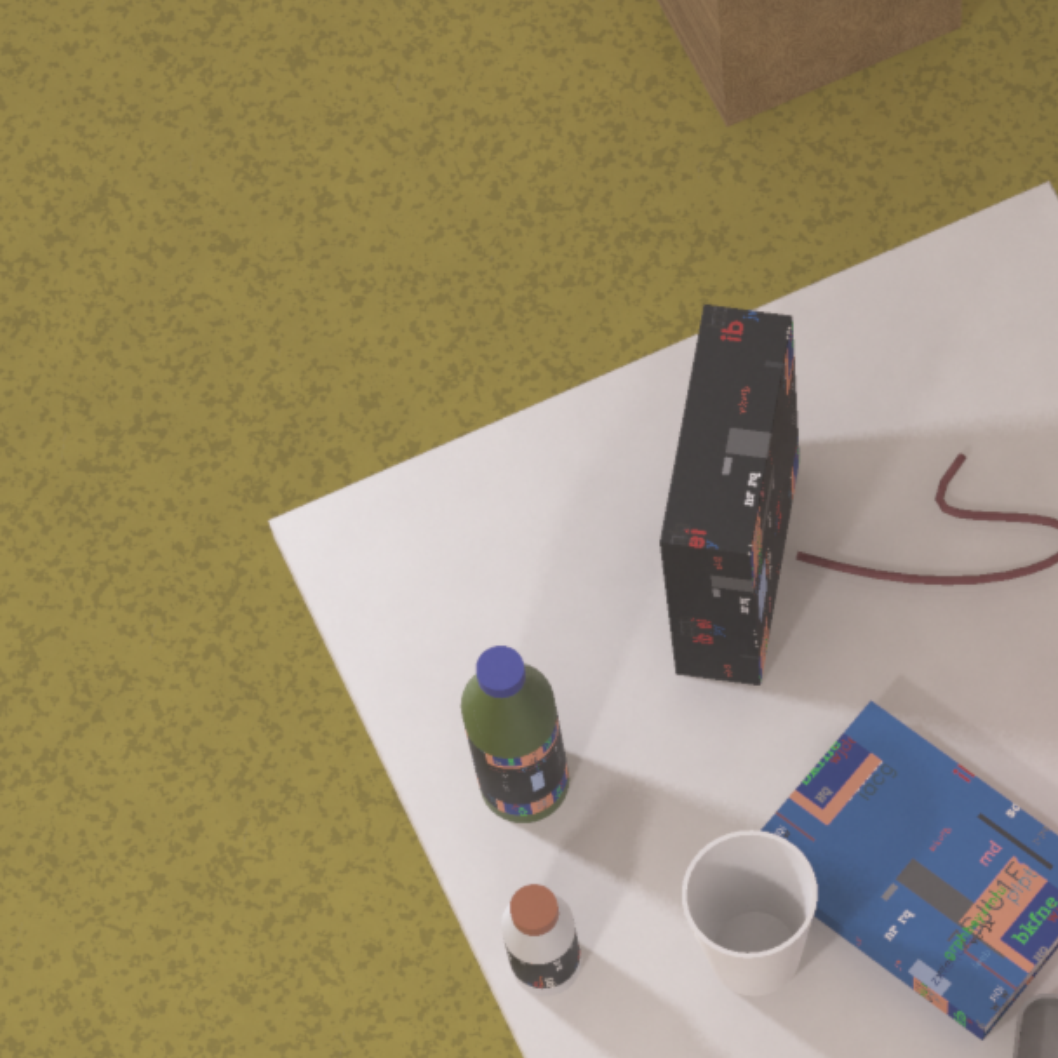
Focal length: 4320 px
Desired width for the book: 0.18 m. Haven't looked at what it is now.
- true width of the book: 0.14 m
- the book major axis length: 0.2 m
